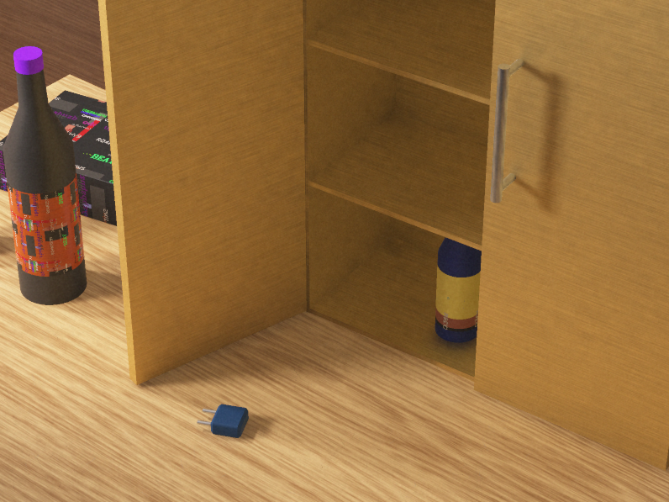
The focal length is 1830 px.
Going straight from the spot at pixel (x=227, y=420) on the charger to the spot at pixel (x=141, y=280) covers 0.6 feet.
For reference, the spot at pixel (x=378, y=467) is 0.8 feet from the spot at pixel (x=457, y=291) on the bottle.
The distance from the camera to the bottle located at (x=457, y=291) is 6.9 feet.
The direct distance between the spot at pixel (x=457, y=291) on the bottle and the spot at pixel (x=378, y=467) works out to 0.8 feet.
